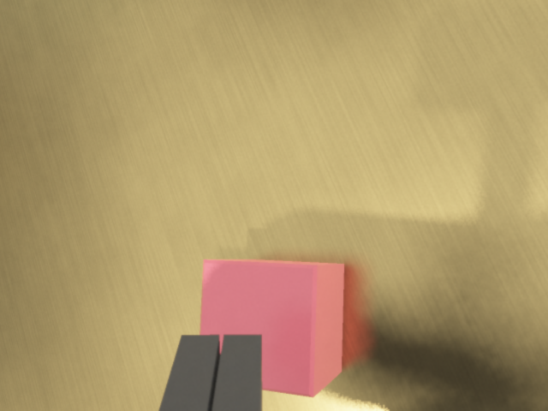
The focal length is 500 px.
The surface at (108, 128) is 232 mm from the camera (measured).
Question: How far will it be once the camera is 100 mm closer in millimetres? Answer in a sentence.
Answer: That comes to 132 mm.

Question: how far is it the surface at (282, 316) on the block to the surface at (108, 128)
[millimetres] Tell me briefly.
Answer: Straight line: 131 mm.

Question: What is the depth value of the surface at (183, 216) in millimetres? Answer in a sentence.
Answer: It's 213 mm away.

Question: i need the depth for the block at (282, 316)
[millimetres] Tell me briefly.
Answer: Depth: 153 mm.

